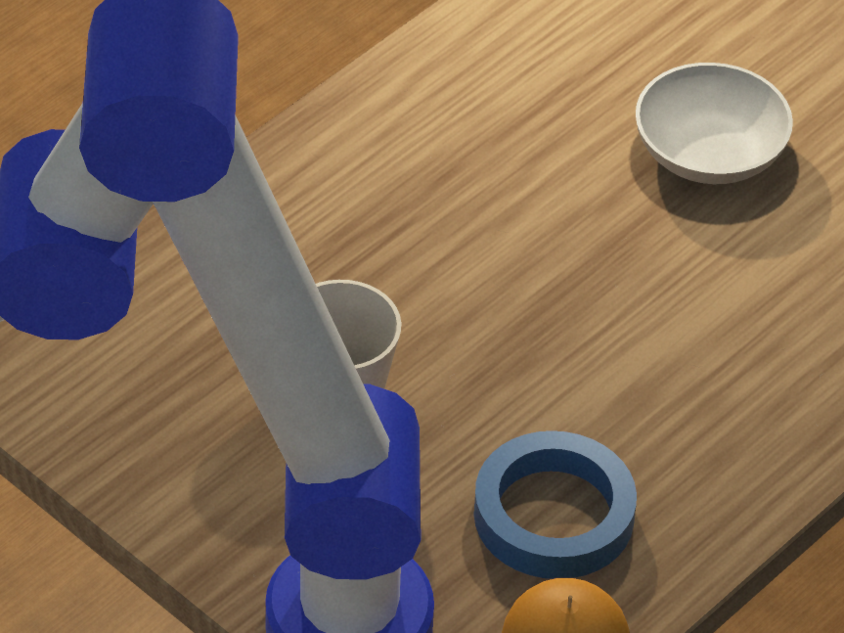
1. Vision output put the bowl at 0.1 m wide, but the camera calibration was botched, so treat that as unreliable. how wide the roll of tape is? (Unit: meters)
0.11 m
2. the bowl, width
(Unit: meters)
It's about 0.11 m across.
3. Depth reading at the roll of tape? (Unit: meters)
It's roughly 2.27 m from the lens.
